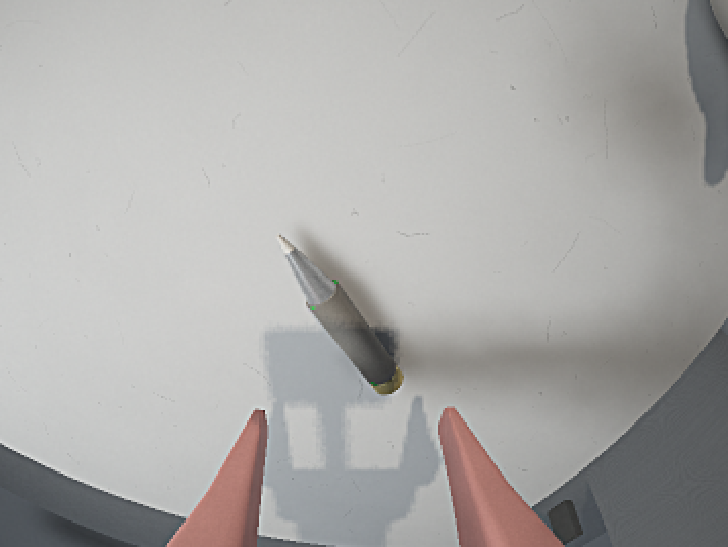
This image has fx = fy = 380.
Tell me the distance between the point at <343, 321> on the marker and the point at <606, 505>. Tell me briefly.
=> Close to 684 mm.
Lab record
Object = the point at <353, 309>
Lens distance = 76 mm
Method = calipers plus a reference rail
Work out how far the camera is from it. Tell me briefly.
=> I'll go with the given 76 mm.
